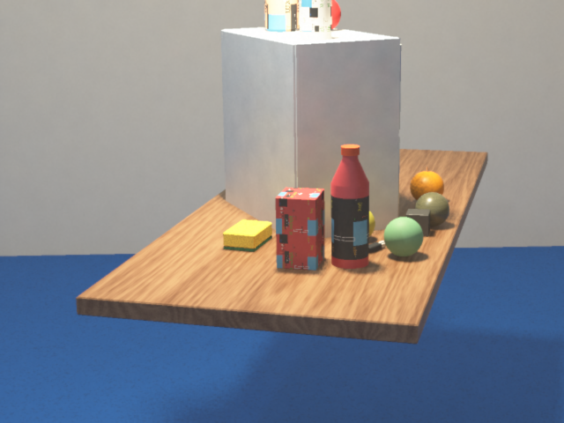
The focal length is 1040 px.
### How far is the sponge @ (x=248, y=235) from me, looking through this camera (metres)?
1.79 m

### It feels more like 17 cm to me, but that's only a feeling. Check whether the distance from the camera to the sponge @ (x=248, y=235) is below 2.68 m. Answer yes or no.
Yes

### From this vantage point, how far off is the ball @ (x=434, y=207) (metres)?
1.9 m

